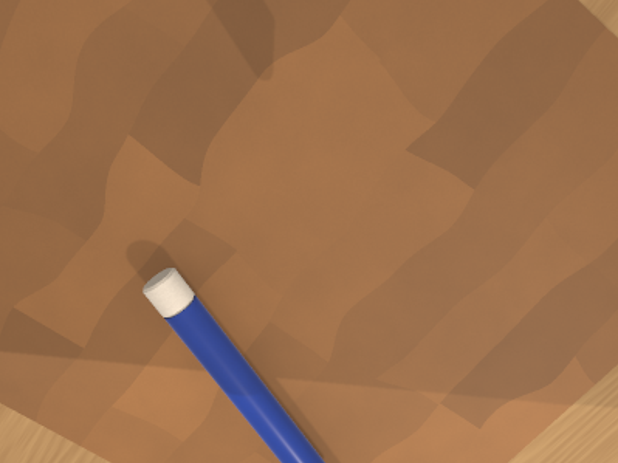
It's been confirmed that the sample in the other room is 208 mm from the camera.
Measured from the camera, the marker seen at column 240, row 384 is 233 mm away.
